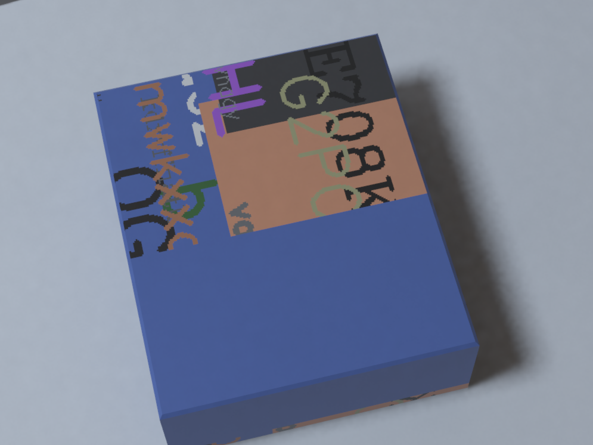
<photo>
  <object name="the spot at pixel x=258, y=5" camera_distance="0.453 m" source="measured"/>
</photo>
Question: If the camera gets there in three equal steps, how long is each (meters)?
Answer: 0.151 m

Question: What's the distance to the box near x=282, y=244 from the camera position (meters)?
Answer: 0.374 m

